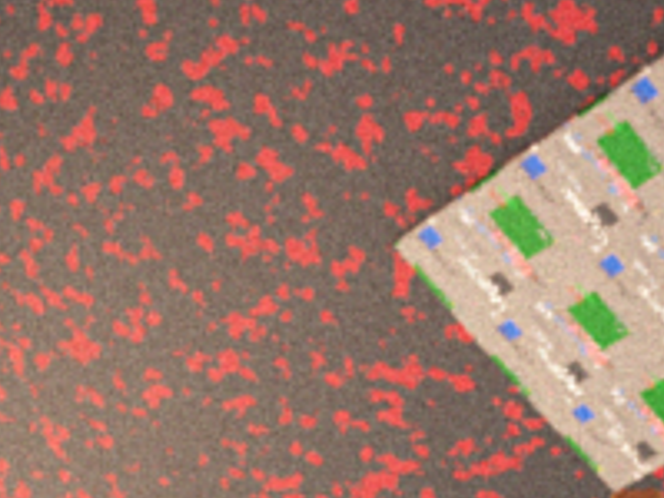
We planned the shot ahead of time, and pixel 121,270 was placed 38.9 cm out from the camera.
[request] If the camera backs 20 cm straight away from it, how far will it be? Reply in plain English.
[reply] It works out to 58.9 cm.
